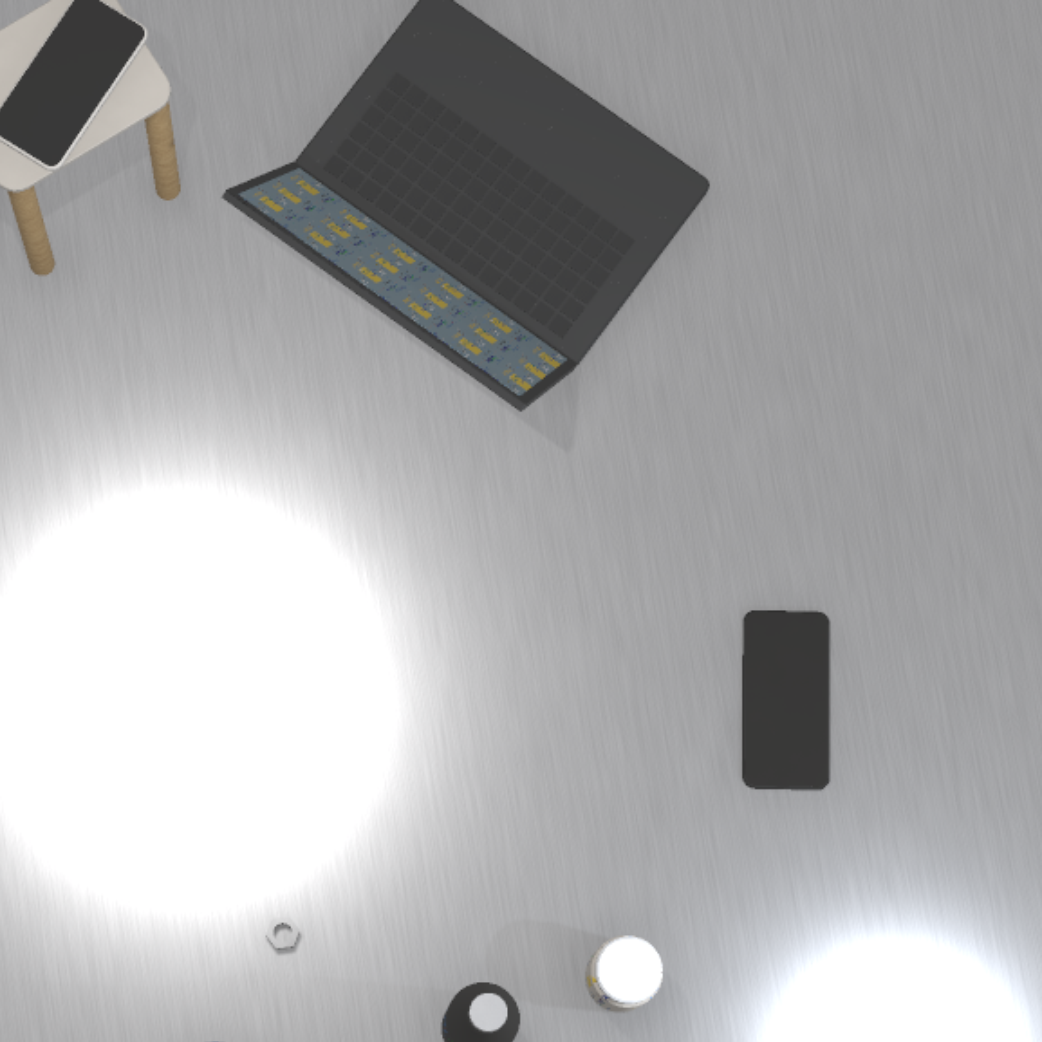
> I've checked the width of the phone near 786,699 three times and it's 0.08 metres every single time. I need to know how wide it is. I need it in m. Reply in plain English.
The width of the phone near 786,699 is 0.08 metres.
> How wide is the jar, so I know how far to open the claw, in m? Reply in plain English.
The width across the jar works out to 0.07 metres.
